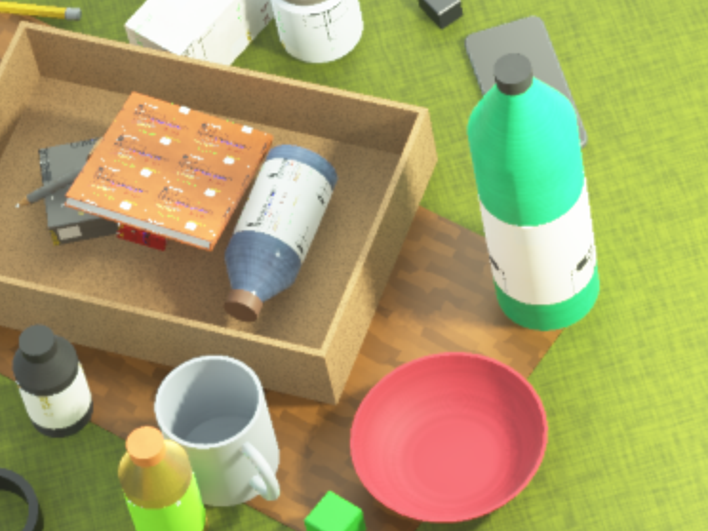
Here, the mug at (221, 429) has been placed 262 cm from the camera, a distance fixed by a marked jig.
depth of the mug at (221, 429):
262 cm.
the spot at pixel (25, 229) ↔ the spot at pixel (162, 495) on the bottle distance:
29 cm.
